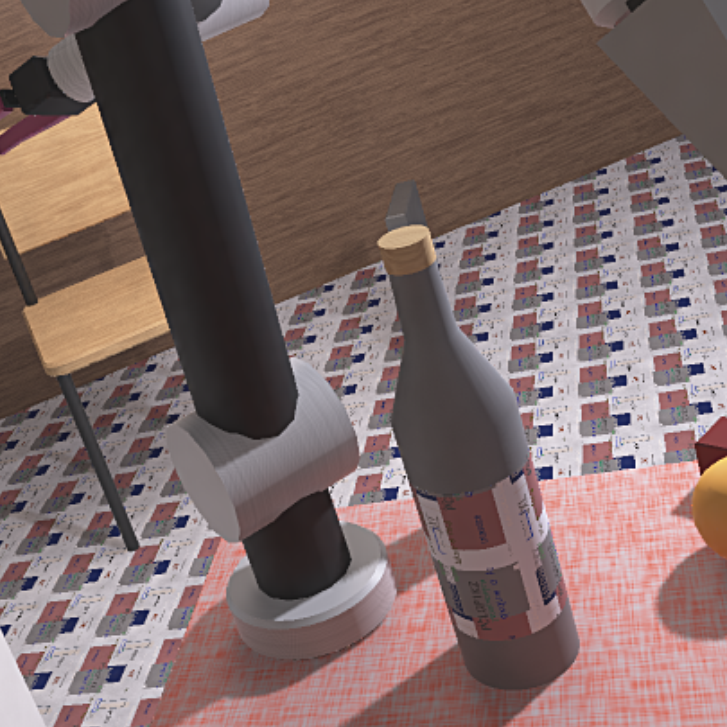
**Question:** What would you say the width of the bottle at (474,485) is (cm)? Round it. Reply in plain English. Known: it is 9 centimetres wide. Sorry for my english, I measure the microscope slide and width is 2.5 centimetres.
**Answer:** 9 centimetres

